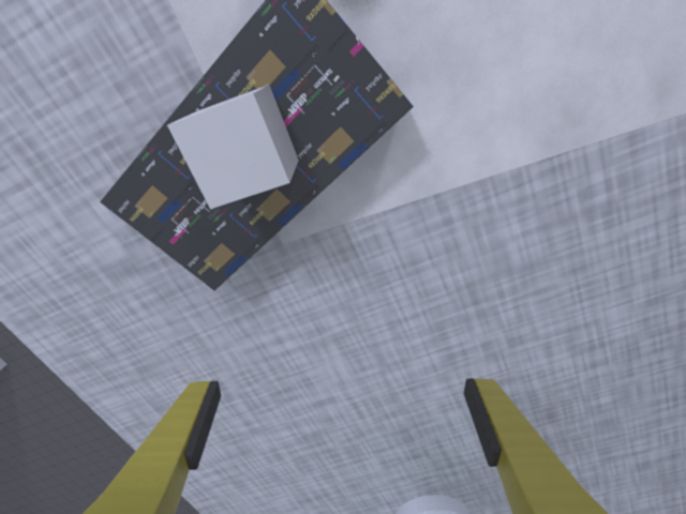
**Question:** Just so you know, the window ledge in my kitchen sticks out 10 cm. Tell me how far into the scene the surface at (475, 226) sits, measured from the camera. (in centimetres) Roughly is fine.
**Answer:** 31

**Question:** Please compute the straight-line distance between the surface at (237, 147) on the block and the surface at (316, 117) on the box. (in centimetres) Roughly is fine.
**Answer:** 6

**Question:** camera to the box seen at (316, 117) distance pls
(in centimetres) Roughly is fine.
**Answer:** 23

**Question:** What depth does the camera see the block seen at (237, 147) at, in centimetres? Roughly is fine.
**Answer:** 20

